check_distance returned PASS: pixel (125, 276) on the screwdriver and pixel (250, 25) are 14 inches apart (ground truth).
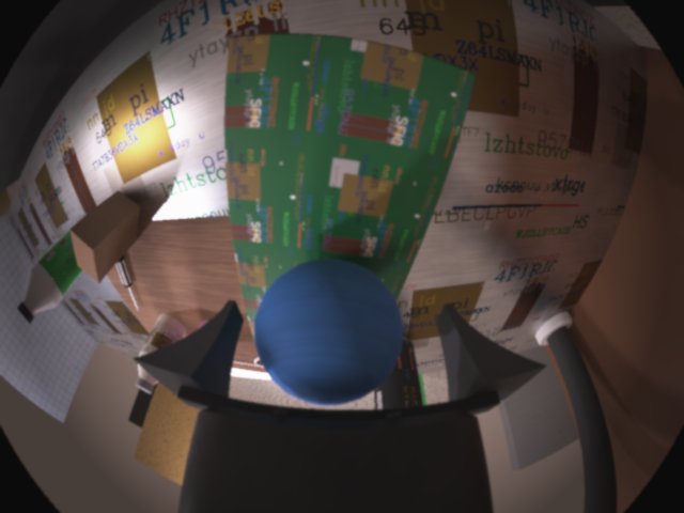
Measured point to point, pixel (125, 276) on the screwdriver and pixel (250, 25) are 14 inches apart.
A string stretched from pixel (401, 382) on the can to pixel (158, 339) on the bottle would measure 14.5 inches.
